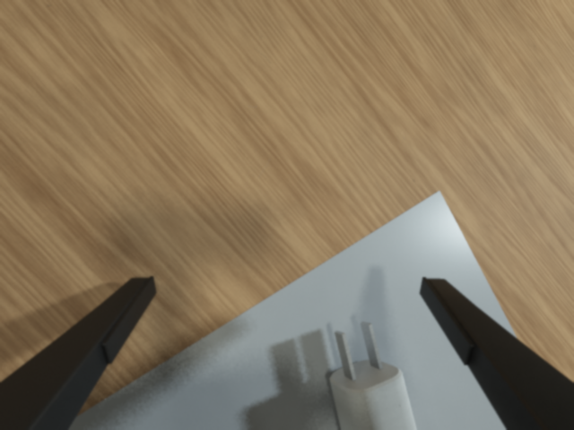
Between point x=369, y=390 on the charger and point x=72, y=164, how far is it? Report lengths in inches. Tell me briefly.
roughly 5.3 inches
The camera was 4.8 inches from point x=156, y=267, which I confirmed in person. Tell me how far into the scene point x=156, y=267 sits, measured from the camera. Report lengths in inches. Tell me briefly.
4.8 inches from the camera.
